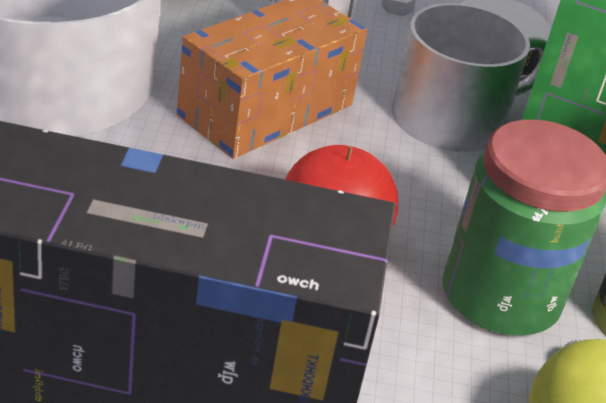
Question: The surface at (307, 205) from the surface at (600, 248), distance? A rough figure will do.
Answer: 41cm

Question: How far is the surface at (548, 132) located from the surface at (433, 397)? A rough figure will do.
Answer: 17cm

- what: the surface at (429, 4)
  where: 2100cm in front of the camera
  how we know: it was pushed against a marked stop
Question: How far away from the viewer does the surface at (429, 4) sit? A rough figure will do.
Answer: 2100cm can't be right. It looks like about 100cm.

